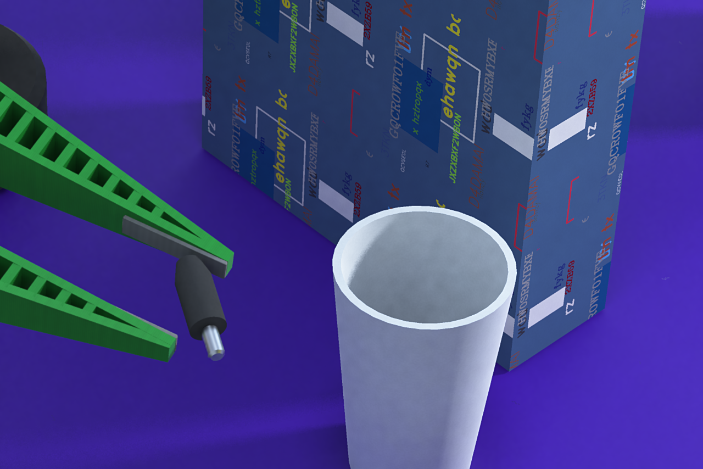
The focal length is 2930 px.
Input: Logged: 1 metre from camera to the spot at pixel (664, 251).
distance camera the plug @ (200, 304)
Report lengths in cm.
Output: Depth: 75.1cm.
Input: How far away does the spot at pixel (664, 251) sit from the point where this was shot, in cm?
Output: It's 100cm.
